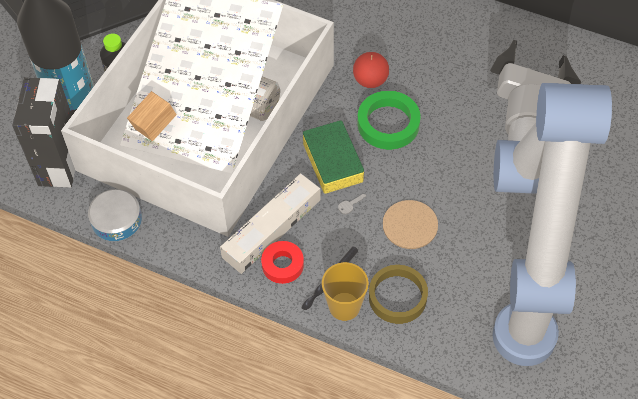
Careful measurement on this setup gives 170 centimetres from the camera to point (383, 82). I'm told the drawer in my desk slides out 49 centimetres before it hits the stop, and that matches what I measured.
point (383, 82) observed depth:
170 centimetres.
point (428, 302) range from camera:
152 centimetres.
